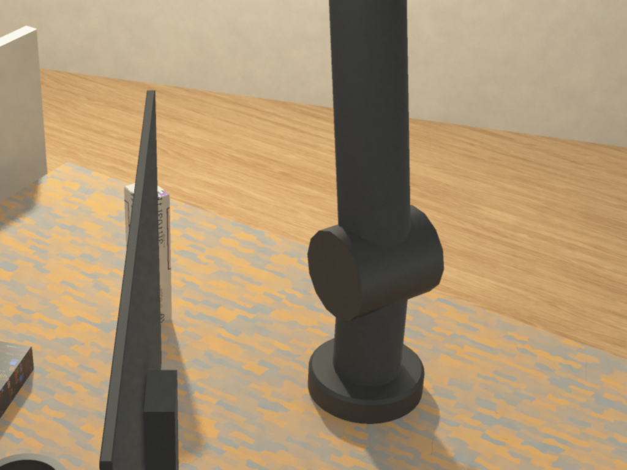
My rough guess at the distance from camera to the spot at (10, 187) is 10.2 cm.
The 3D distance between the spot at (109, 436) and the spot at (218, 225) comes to 105 cm.
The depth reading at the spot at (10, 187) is 194.7 cm.
